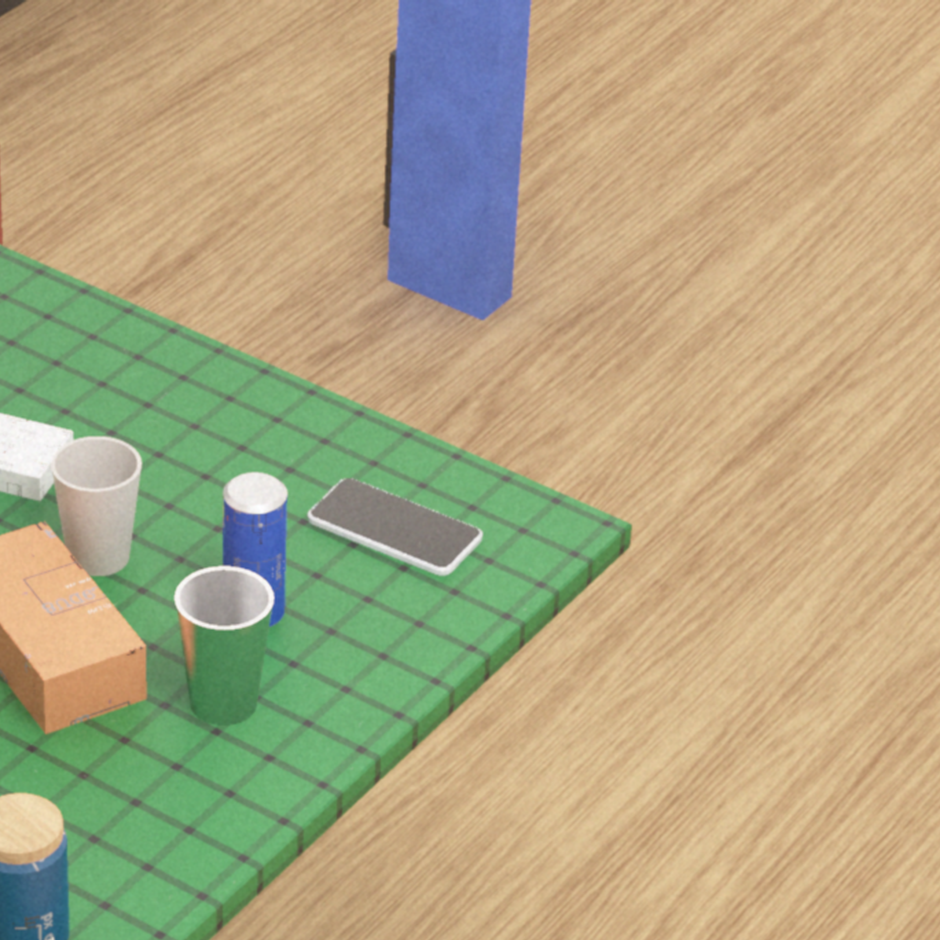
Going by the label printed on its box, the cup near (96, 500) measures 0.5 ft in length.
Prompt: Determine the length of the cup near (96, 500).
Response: 0.5 ft

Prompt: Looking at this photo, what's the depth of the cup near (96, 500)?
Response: 13.2 ft

